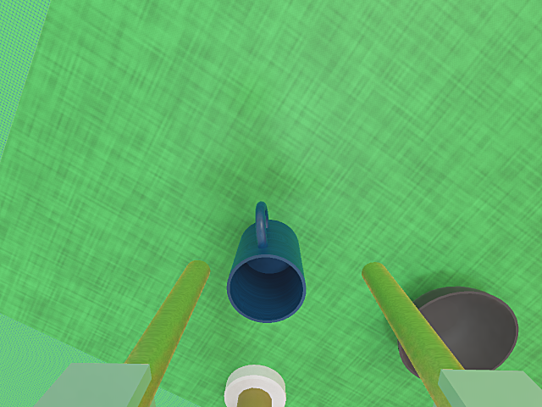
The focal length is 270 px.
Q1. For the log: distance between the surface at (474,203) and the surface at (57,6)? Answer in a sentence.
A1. In the real scene, the surface at (474,203) and the surface at (57,6) are separated by 49.5 centimeters, point to point.

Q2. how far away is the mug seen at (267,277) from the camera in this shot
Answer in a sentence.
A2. The distance from the camera to the mug seen at (267,277) is 33.8 centimeters.

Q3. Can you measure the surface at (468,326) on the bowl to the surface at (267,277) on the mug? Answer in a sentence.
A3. The Euclidean distance from the surface at (468,326) on the bowl to the surface at (267,277) on the mug measures 27.7 centimeters.

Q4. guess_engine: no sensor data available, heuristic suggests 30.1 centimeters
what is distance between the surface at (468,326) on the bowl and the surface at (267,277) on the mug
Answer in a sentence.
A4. Taking depth into account, the surface at (468,326) on the bowl and the surface at (267,277) on the mug are 27.7 centimeters apart.

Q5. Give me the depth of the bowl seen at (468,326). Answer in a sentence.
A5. The bowl seen at (468,326) has a depth from the camera of 35.9 centimeters.

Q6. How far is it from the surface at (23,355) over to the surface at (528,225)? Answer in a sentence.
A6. Between the surface at (23,355) and the surface at (528,225), the distance is 238.1 centimeters.

